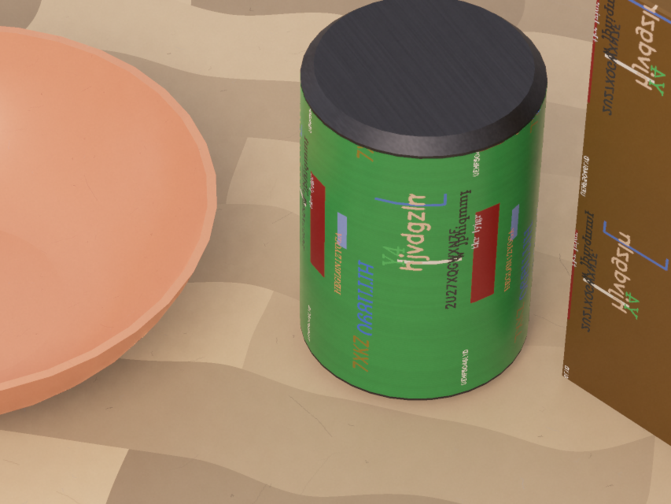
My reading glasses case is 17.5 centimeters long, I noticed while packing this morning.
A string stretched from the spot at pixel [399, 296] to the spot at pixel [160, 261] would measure 9 centimeters.
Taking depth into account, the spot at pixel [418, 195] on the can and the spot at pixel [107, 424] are 13.2 centimeters apart.
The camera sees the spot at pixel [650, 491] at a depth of 86.8 centimeters.
